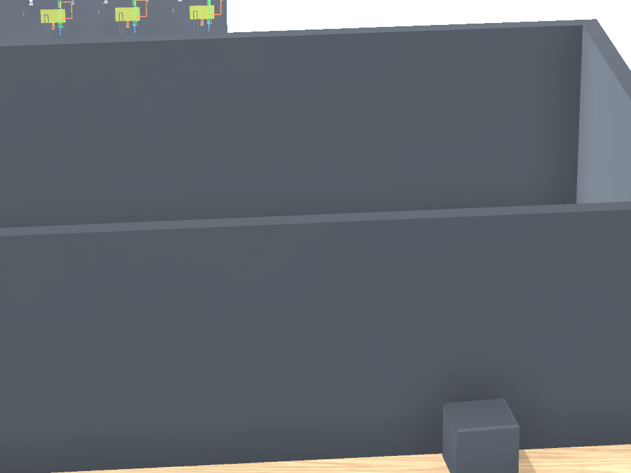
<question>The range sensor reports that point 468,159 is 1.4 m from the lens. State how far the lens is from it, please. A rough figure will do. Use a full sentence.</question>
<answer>Measured from the camera, point 468,159 is 1.4 m away.</answer>
